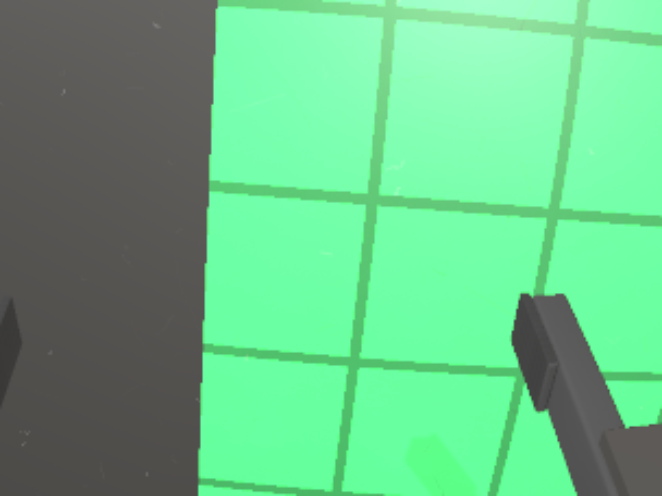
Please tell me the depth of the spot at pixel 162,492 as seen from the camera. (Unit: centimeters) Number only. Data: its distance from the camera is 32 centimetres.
32

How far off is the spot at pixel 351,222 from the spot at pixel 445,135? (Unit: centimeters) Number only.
4.2

